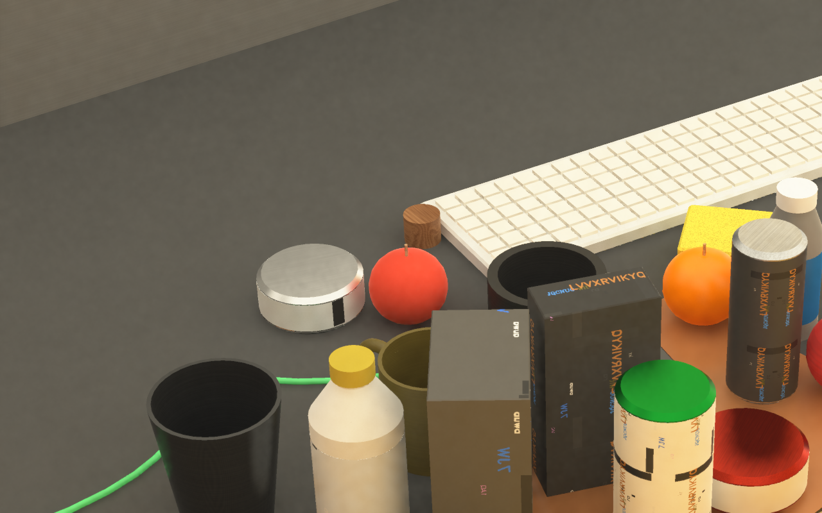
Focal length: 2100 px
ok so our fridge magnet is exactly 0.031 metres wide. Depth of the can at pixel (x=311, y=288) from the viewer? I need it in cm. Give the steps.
Real span ≈ 8.3 cm
Edges: (257, 292), (363, 285)
Span in the image = √((363 - 257)² + (292 - 285)²) = 106 px
Distance = focal length × real span / span in the image = 2100 × 8.3 / 106 = 164.4 cm
